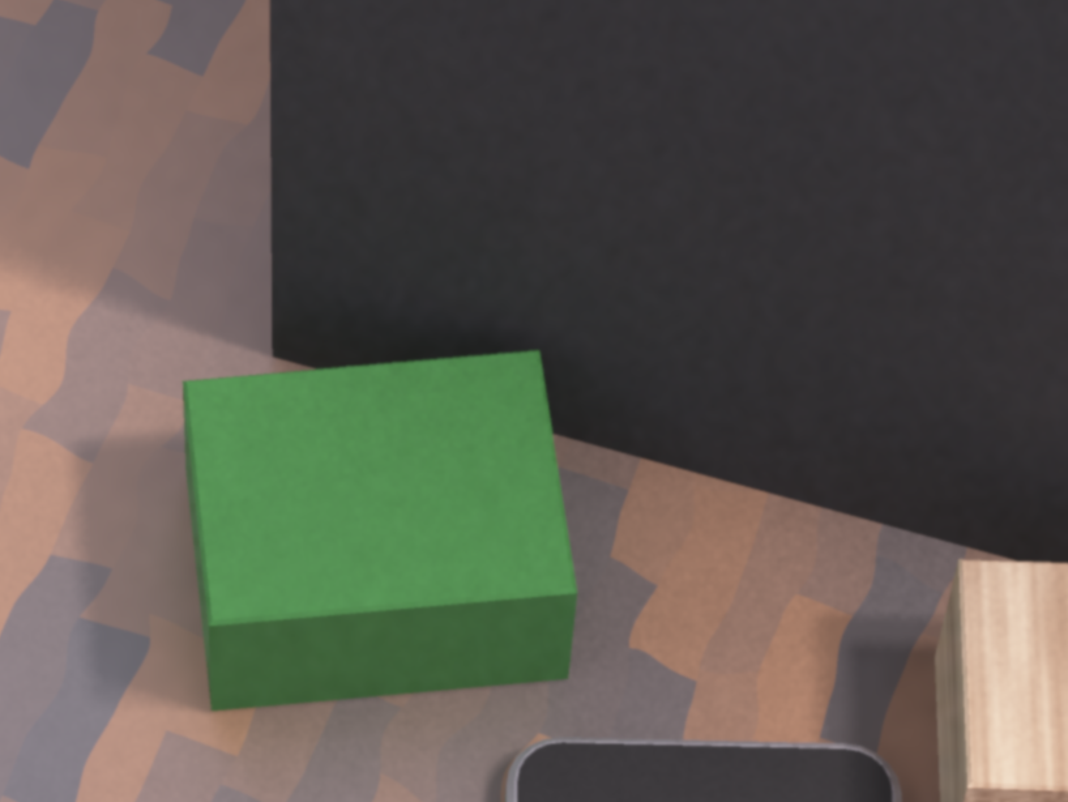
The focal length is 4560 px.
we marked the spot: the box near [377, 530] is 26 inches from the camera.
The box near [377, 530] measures 2 inches across.
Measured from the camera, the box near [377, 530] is 26 inches away.
